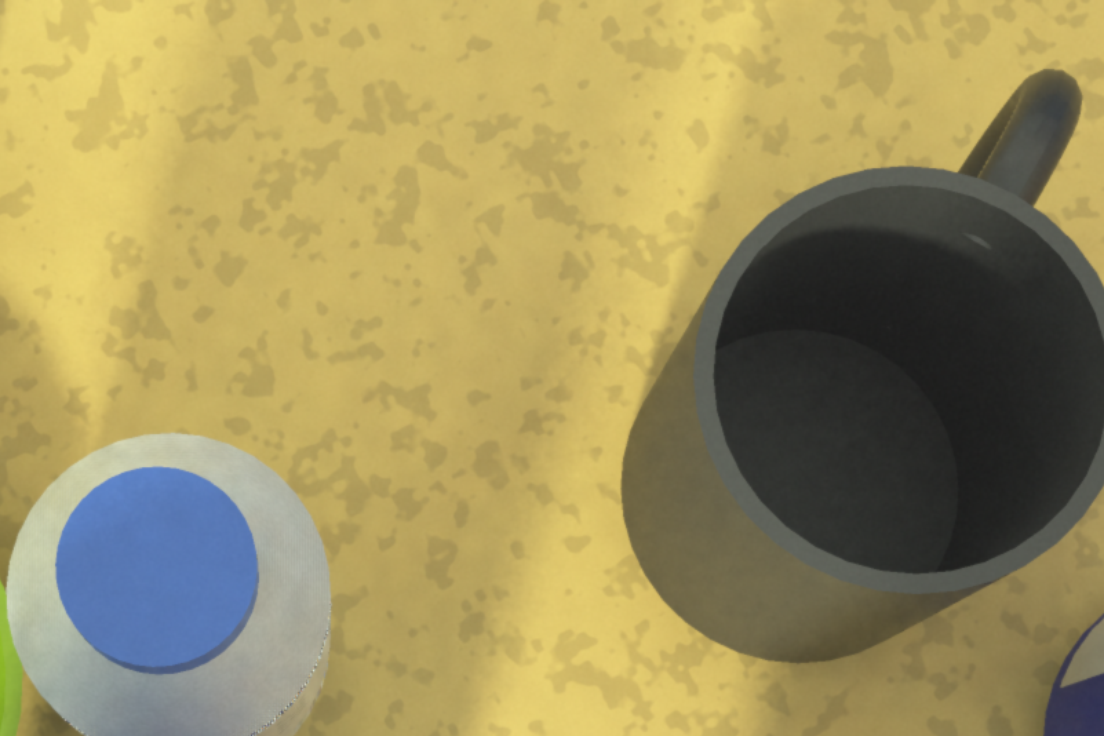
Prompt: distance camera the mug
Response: Roughly 55.3 centimeters from the viewpoint.

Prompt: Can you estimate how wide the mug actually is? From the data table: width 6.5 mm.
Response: It looks closer to 6.5 centimeters, so I'd double-check that 6.5 mm.

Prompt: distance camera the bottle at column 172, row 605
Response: I'd estimate 43.9 centimeters.

